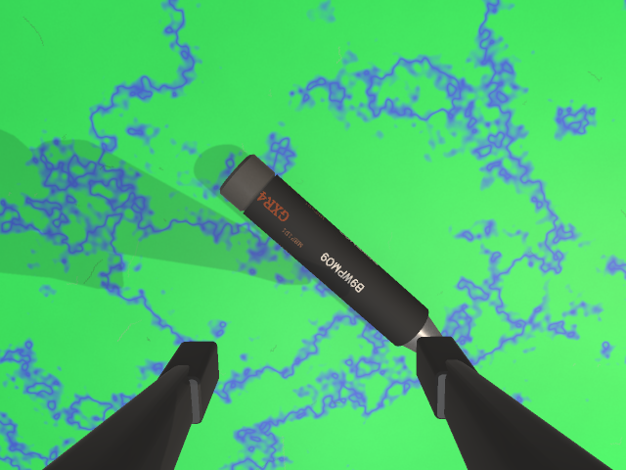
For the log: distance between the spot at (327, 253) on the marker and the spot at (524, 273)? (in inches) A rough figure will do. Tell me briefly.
Approximately 3 inches.

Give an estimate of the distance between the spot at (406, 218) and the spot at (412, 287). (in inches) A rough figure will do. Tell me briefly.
Roughly 1 inch.

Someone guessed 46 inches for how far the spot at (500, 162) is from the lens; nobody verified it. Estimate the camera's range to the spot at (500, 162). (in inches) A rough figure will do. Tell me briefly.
I'd say 6 inches.

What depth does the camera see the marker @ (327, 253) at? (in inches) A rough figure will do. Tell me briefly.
The depth is 6 inches.

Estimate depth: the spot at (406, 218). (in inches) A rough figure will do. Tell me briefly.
It's roughly 7 inches from the lens.

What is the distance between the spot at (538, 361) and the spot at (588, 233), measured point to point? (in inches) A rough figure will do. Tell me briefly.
Estimated: 2 inches.

